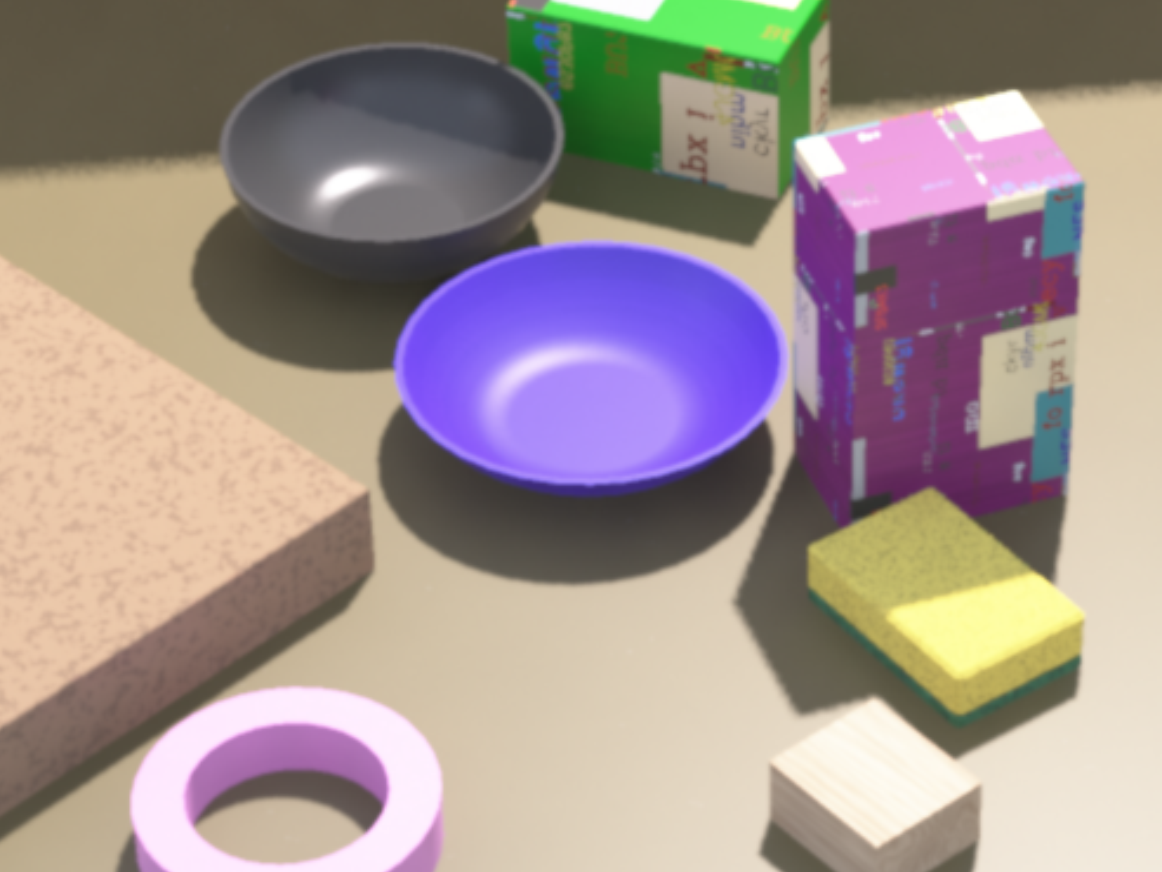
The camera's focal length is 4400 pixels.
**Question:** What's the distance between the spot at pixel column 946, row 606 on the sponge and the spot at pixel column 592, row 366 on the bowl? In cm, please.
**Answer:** around 23 cm

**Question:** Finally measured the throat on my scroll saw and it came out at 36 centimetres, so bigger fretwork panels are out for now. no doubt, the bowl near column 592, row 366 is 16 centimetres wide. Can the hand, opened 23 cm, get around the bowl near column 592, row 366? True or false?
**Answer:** true

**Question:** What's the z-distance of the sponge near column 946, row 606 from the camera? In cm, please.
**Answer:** around 169 cm

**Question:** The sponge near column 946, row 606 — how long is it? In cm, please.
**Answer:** around 10 cm

